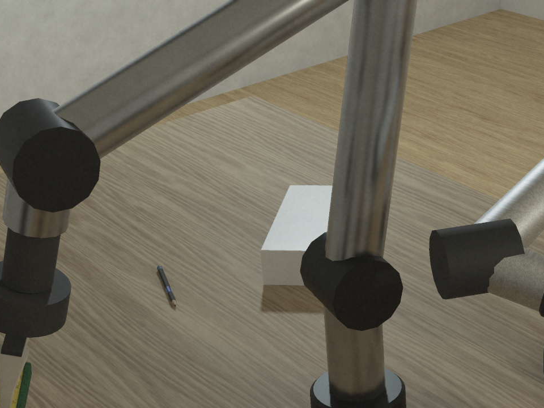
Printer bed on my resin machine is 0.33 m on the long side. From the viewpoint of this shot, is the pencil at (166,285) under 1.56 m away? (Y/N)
N
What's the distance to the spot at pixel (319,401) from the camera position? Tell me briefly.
The range from the camera to the spot at pixel (319,401) is 1.52 m.
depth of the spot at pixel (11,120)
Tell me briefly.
Seen from the camera, the spot at pixel (11,120) lies at a depth of 1.26 m.
